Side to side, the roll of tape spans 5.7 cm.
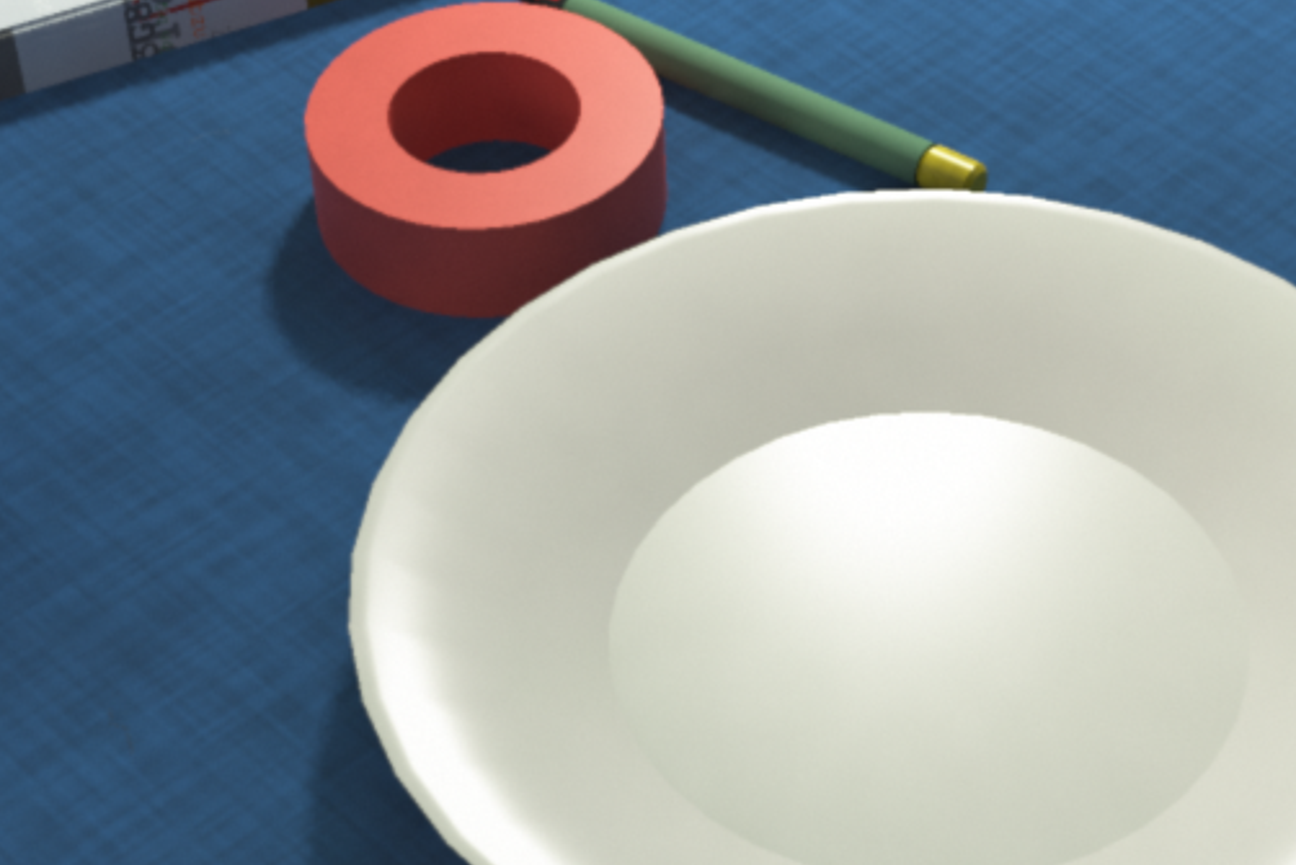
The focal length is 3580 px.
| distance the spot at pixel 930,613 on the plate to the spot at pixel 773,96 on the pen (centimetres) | 12 |
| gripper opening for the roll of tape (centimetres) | 5.7 |
